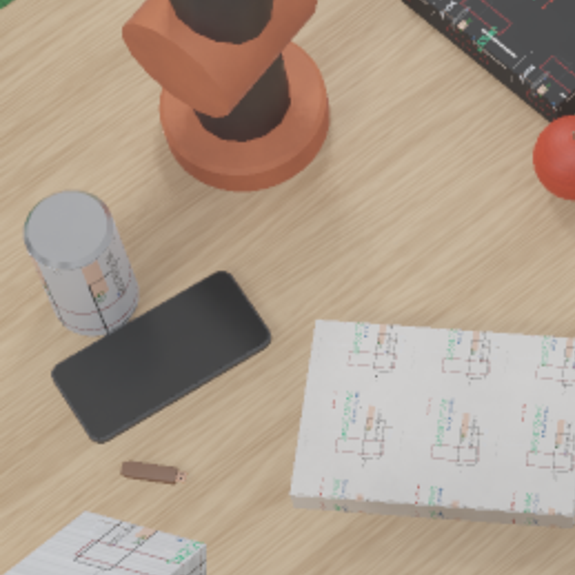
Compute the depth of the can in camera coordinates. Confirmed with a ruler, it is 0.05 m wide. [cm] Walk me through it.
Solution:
Actual span = 5.0 cm (given)
Opposite edges: (41, 279), (123, 246)
Span in pixels = √((123 - 41)² + (279 - 246)²) = 88 px
Focal length ≈ 3030 px
Distance = focal length × actual span / span in pixels = 3030 × 5.0 / 88 = 172.2 cm
